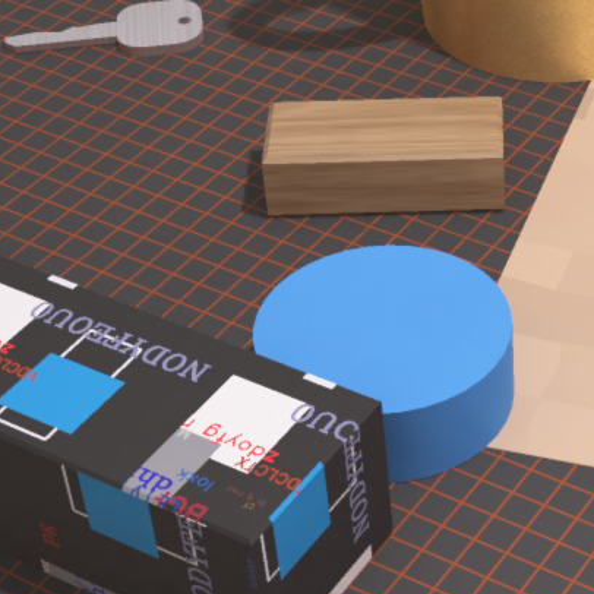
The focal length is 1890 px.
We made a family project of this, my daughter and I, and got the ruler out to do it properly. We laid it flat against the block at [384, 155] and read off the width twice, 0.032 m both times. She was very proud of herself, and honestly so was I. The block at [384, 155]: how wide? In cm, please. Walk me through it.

Physical span = 3.2 cm, as given
No estimate is needed, so the answer is 3.2 cm.
